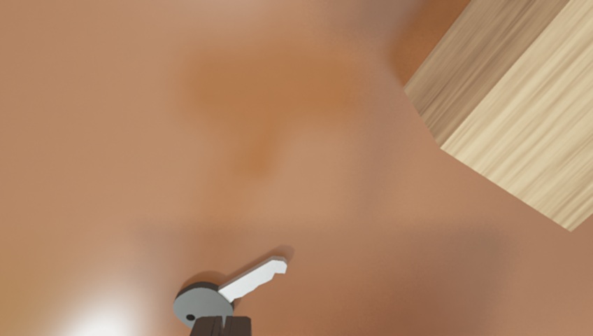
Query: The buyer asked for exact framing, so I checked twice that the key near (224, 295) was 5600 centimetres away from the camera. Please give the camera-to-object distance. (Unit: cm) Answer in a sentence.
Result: Roughly 18.1 centimetres. The 5600 centimetres figure must have the wrong number or unit.
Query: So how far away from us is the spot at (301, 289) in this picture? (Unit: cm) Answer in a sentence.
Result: I'd estimate 18.4 centimetres.
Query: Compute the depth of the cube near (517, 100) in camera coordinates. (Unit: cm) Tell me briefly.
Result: Around 9.8 centimetres.
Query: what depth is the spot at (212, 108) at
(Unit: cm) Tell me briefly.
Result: Estimated at 14.7 centimetres.
